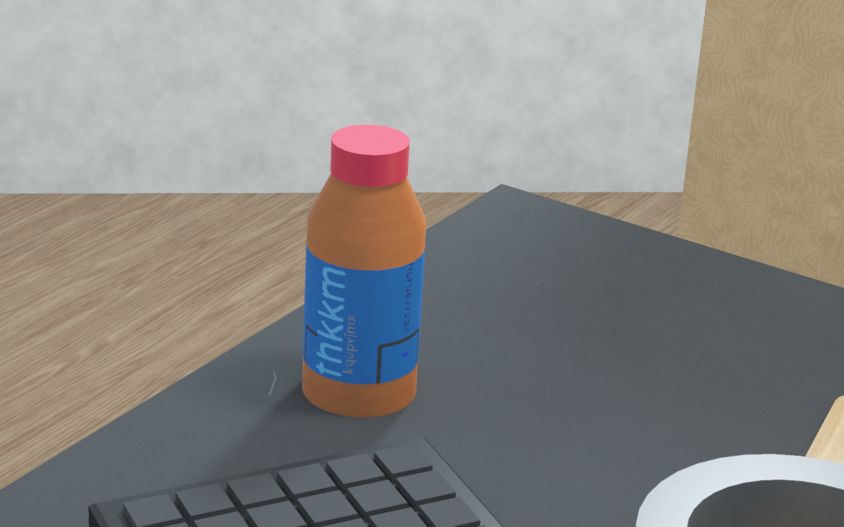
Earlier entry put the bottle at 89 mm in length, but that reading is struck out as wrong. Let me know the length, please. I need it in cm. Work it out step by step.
Depth ≈ 76.9 cm
Edge pixels: (356, 416), (371, 124)
Size in the image = √((371 − 356)² + (416 − 124)²) = 292 px
Focal length ≈ 1980 px
Actual size = depth × size in the image / focal length = 76.9 × 292 / 1980 = 11.3 cm
